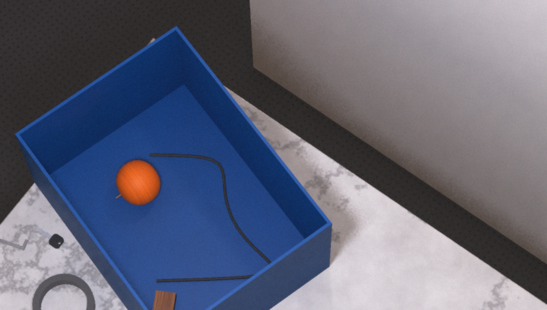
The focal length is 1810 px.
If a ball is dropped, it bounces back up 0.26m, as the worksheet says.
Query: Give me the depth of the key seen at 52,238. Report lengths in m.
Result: 2.91m
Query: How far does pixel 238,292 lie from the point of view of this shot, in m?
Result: 2.66m
